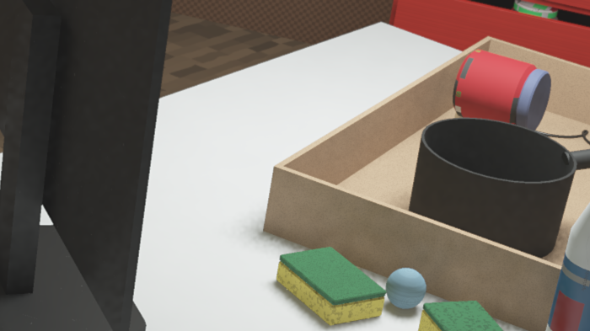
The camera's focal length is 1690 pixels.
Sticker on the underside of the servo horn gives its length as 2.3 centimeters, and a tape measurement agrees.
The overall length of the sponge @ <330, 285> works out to 11 centimeters.
